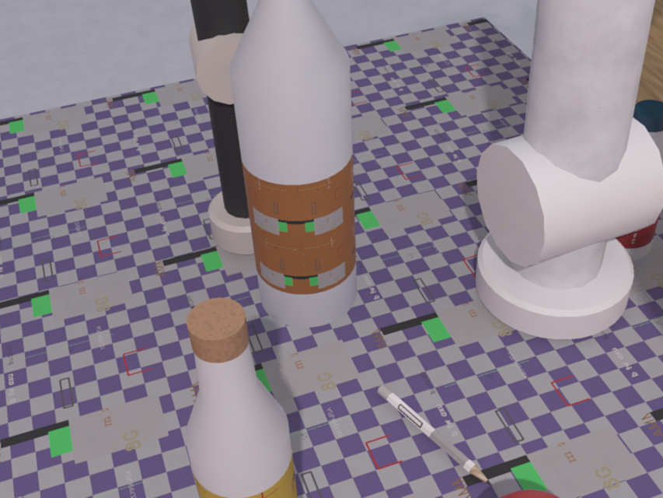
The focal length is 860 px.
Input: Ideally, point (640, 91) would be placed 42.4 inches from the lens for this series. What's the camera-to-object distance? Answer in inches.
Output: It's 45.7 inches away.
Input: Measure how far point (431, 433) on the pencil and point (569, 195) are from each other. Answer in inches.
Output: About 8.1 inches.
